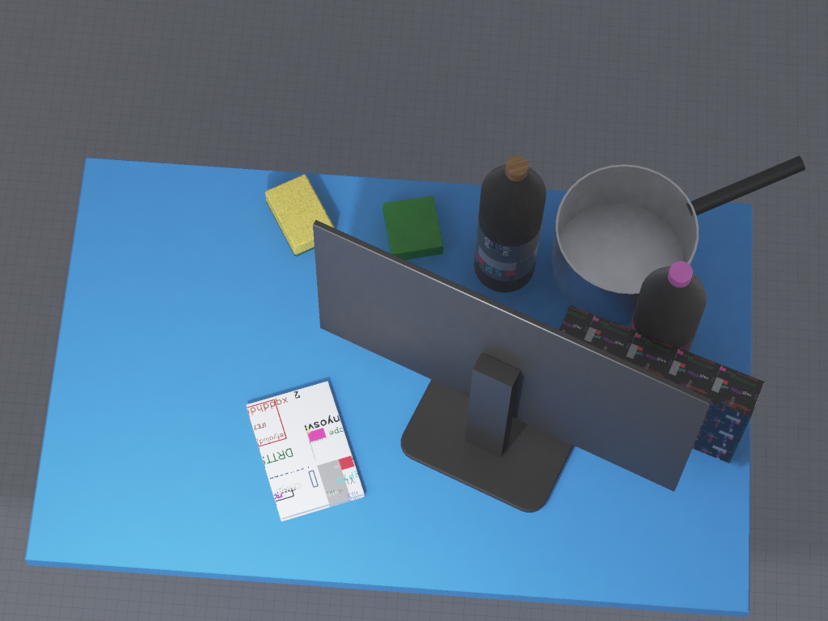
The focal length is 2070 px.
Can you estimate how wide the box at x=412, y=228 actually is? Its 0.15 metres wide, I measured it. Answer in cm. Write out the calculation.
Real size = 15.0 cm, as given
So the width is 15.0 cm.
